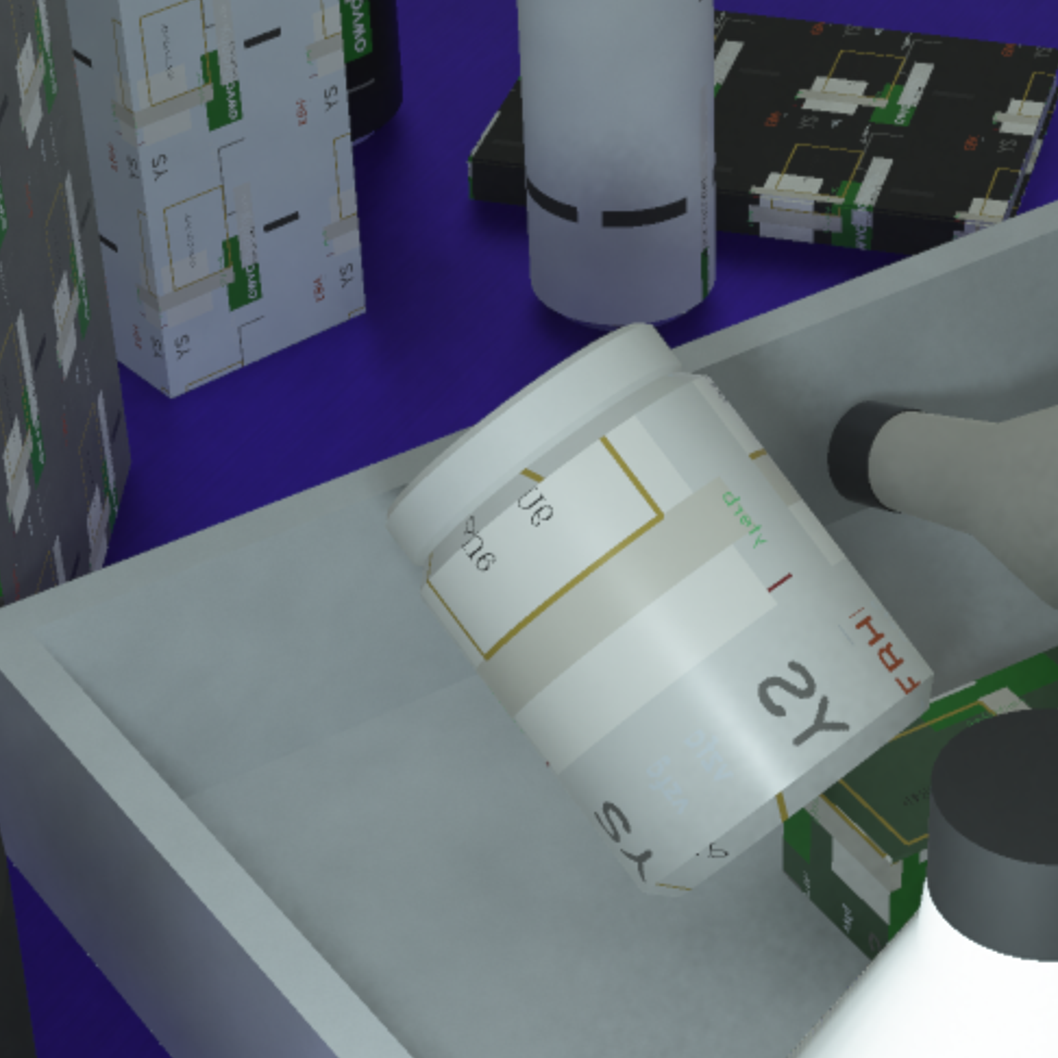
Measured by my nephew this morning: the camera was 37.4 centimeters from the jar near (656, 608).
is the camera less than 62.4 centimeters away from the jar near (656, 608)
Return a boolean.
true
